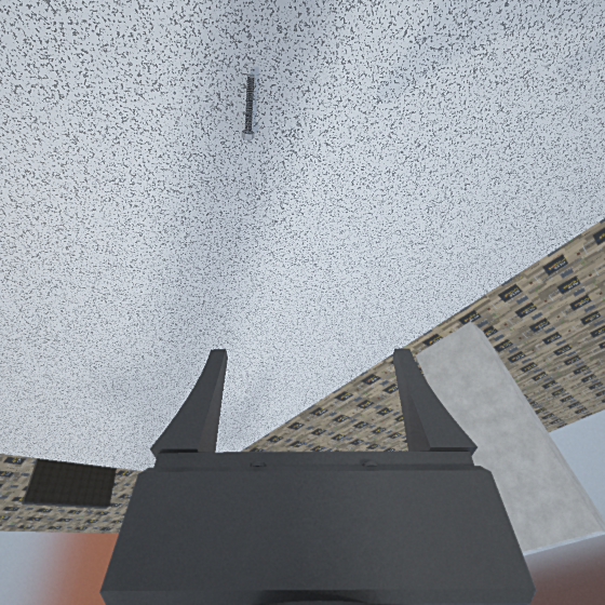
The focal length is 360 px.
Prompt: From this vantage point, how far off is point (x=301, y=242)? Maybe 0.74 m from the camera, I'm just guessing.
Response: 0.265 m

